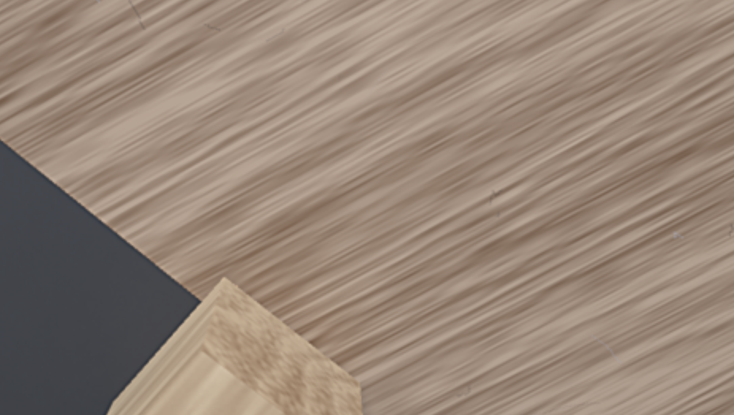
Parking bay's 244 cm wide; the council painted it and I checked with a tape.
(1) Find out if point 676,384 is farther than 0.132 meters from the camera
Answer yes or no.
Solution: yes
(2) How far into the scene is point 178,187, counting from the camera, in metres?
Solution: 0.158
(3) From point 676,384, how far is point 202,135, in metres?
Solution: 0.101
